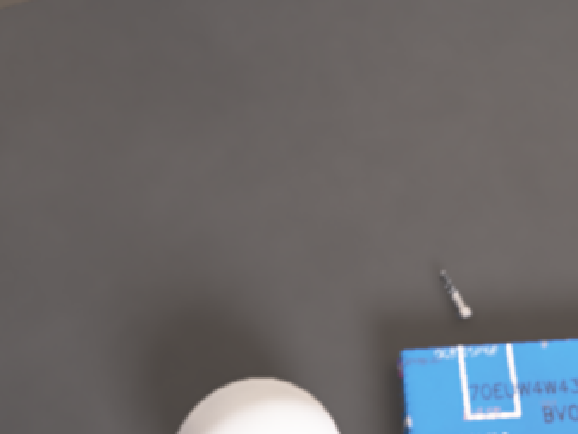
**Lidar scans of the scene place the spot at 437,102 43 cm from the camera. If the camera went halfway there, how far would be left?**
It works out to 21.5 cm.

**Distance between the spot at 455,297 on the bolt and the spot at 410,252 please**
I get 3.2 cm.

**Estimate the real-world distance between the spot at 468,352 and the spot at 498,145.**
It comes to 11.9 cm.

